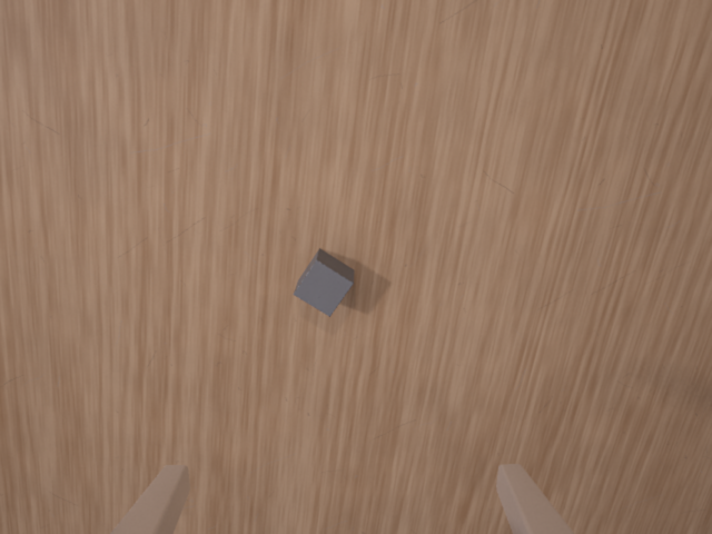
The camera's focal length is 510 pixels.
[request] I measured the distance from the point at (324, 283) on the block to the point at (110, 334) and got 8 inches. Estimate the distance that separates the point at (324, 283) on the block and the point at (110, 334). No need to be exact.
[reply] 8 inches
